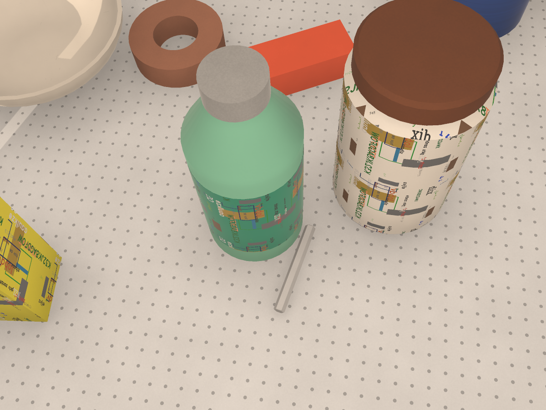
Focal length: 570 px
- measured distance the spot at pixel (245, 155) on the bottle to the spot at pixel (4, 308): 16.3 cm
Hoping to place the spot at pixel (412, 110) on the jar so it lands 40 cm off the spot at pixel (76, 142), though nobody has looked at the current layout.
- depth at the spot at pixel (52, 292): 33.2 cm
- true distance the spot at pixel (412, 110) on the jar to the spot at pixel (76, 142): 24.1 cm
